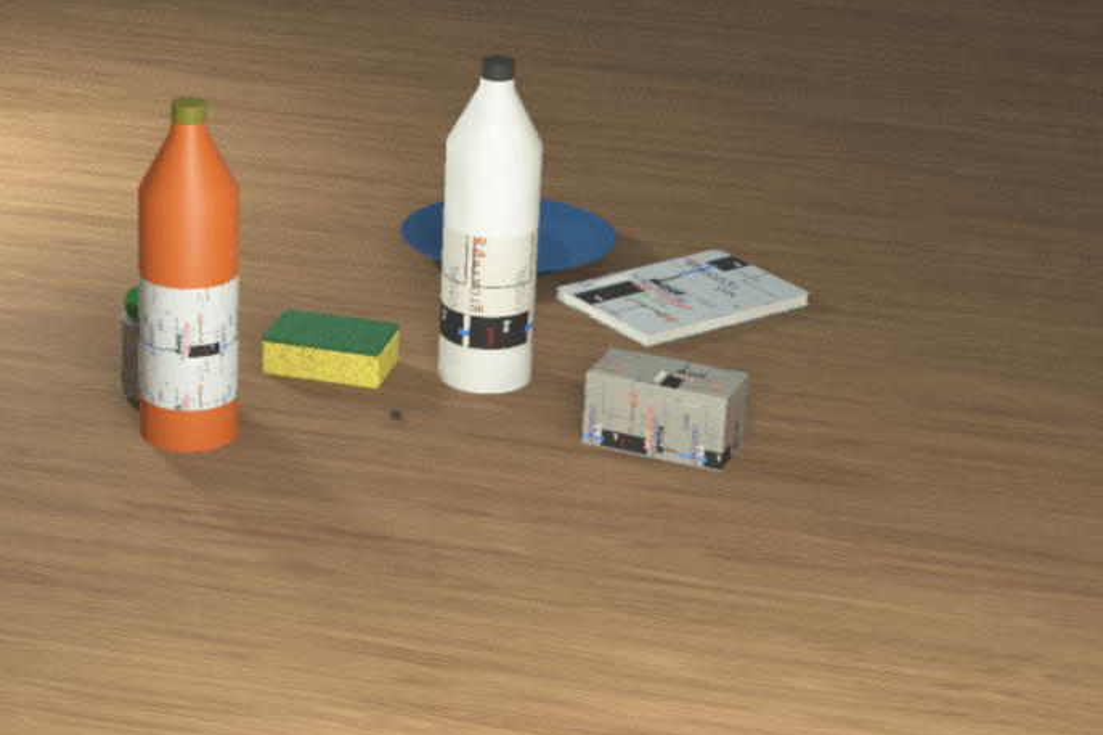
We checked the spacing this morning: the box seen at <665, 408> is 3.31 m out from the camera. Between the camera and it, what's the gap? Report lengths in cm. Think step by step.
Depth = 331.0 cm, as given
Answer: 331.0 cm
